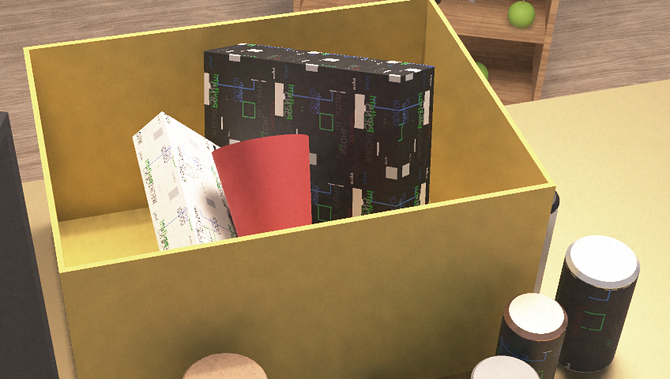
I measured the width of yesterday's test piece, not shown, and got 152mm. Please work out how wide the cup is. 71mm.
